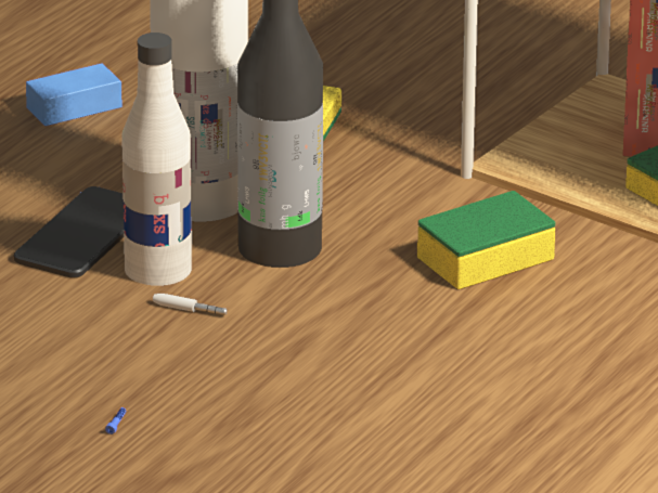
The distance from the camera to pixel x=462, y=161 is 13.3 ft.
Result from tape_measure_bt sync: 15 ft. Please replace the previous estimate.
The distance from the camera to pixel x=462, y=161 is 15 ft.
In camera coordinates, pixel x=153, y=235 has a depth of 14.3 ft.
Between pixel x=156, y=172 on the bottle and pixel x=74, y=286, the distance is 0.5 ft.
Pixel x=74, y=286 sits 14.4 ft from the camera.
